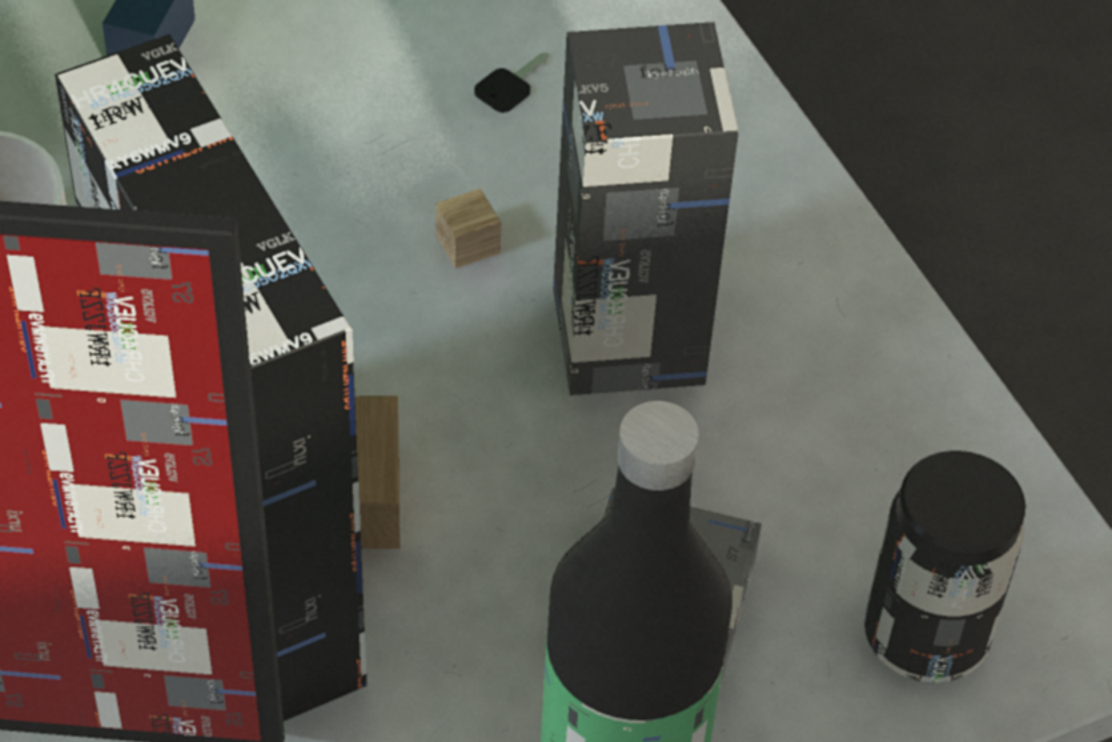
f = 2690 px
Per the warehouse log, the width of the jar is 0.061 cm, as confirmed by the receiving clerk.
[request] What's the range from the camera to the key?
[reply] Approximately 1.543 metres.
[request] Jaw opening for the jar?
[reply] Roughly 0.061 metres. The 0.061 cm figure must have the wrong number or unit.
